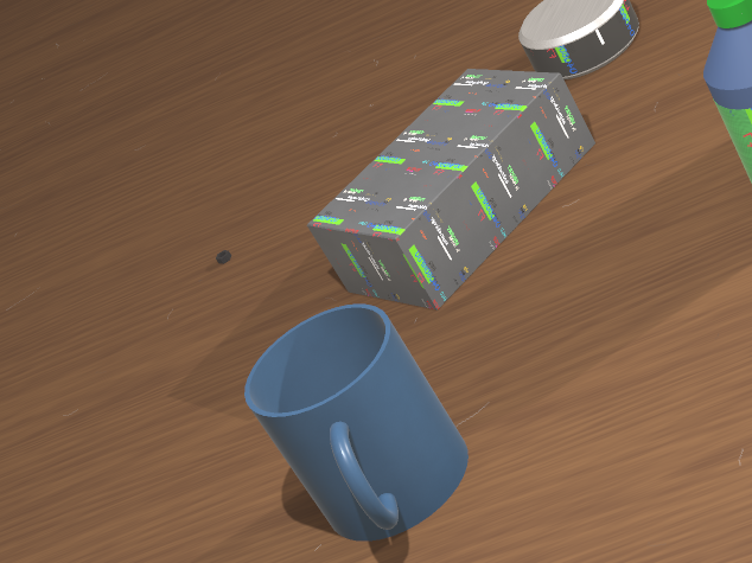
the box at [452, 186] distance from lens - 45 inches
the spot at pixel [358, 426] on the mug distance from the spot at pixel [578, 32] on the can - 17.6 inches
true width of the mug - 3.3 inches
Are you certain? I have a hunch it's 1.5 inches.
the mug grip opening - 3.3 inches
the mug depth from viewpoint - 37.3 inches
